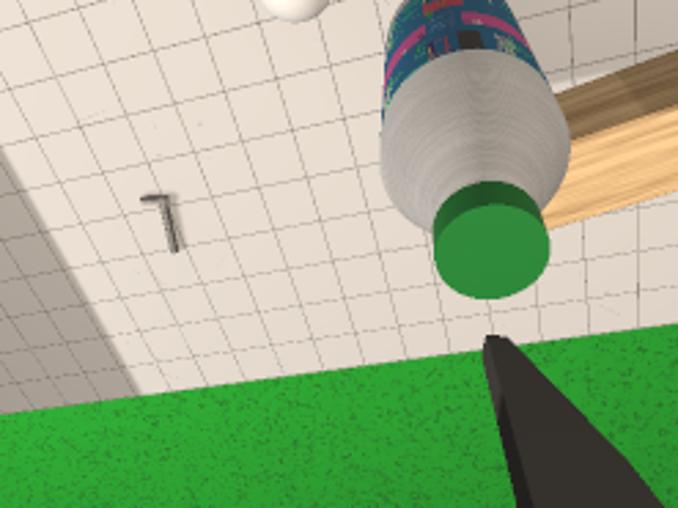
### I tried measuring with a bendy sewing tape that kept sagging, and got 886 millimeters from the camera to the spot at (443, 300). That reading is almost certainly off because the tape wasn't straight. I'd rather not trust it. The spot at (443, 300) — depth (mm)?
~422 millimeters

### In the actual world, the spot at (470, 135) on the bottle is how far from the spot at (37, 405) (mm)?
~432 millimeters

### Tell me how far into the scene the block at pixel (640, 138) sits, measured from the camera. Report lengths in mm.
~297 millimeters

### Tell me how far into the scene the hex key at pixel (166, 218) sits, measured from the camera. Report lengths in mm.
~398 millimeters

